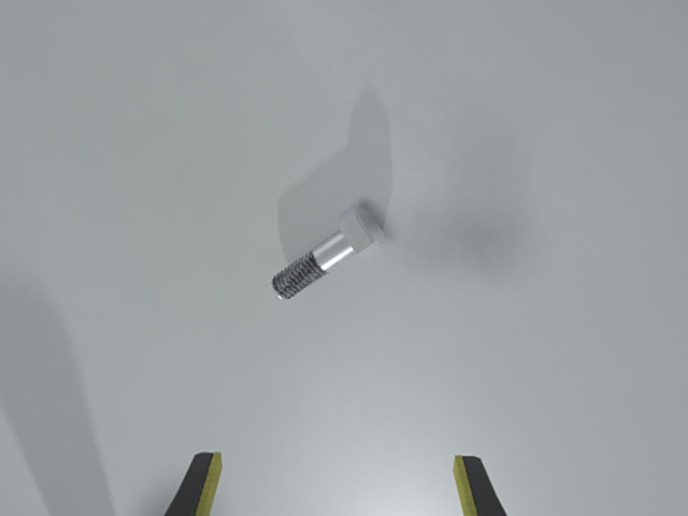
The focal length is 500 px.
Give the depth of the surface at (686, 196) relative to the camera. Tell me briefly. Measured from the camera, the surface at (686, 196) is 22.9 cm away.
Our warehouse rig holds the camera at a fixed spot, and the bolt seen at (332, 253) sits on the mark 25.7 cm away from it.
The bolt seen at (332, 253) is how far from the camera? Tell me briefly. The distance between the lens and the bolt seen at (332, 253) is 25.7 cm.
